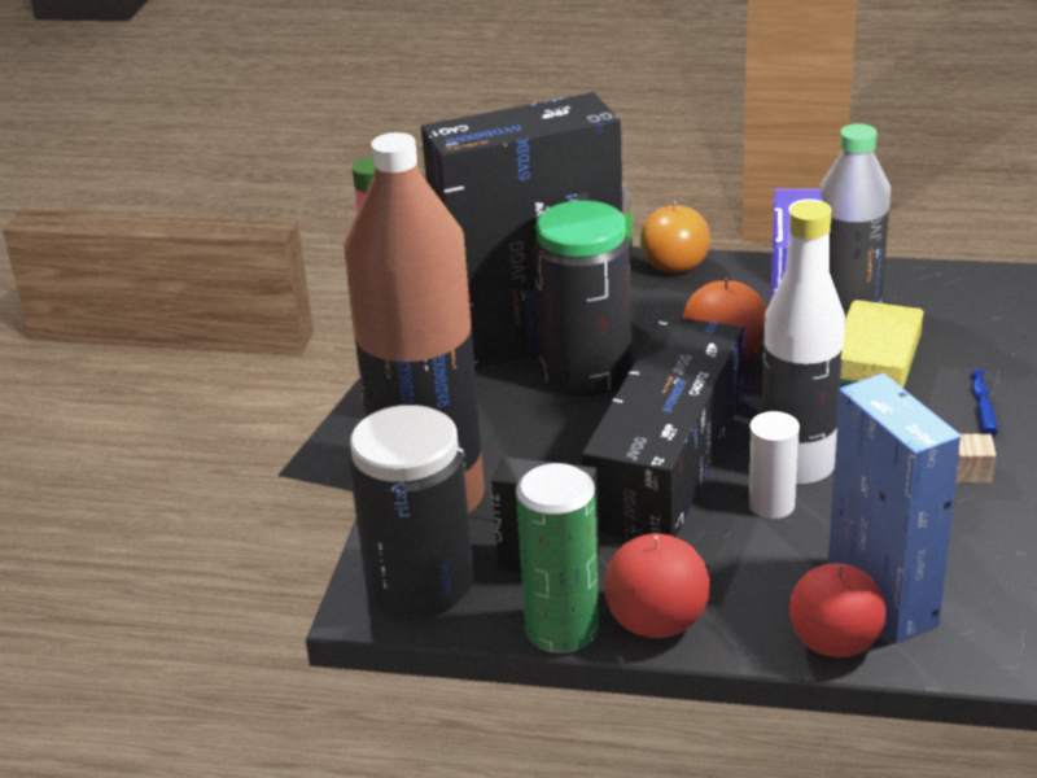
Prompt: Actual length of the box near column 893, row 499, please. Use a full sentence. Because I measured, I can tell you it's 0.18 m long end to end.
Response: The span of the box near column 893, row 499 along its longest direction is 0.18 m.

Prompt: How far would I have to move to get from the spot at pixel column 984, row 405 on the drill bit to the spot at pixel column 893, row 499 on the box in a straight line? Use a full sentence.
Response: Measured in 3D, the distance from the spot at pixel column 984, row 405 on the drill bit to the spot at pixel column 893, row 499 on the box is 0.305 m.

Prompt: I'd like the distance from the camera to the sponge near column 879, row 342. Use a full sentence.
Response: The camera sees the sponge near column 879, row 342 at a depth of 1.453 m.

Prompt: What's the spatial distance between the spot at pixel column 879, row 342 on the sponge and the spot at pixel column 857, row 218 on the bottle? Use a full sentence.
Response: Measured in 3D, the distance from the spot at pixel column 879, row 342 on the sponge to the spot at pixel column 857, row 218 on the bottle is 0.113 m.

